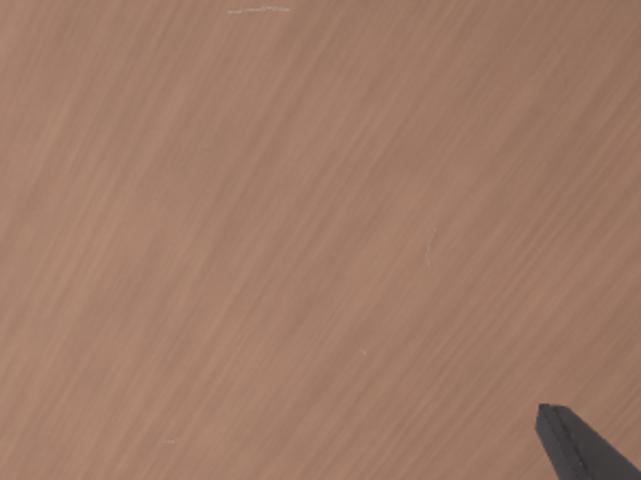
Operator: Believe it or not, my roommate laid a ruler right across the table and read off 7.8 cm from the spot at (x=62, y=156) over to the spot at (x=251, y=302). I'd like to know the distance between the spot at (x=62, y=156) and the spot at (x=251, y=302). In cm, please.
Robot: No need to estimate: it's 7.8 cm.
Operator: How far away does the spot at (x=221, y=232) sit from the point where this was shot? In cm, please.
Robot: Depth: 26.2 cm.
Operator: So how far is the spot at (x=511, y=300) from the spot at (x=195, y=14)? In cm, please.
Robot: It comes to 14 cm.
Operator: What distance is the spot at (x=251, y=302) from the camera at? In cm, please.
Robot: That's 27.2 cm.
